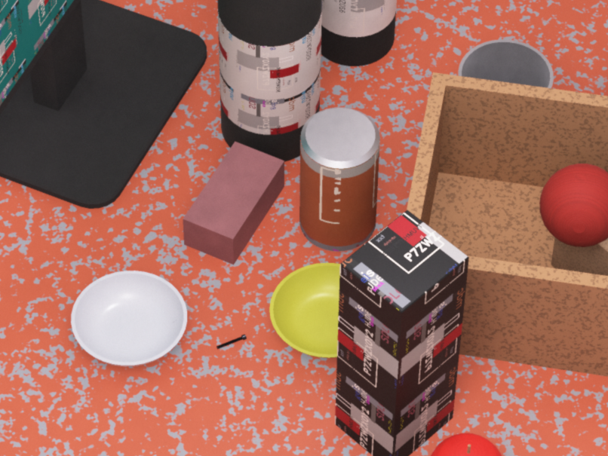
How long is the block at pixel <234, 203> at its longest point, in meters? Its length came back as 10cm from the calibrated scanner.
0.1 m

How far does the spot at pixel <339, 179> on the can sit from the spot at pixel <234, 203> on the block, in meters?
0.11 m

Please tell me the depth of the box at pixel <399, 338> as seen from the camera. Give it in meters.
1.8 m

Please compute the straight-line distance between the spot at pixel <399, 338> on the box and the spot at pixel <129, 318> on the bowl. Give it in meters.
0.31 m

